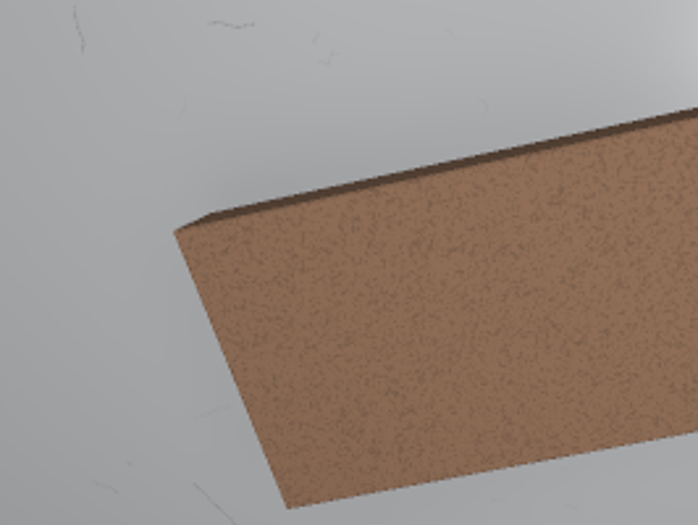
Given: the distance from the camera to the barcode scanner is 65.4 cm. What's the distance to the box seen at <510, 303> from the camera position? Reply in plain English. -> Somewhere near 20.7 cm.
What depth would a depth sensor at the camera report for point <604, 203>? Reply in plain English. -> The depth is 19.3 cm.
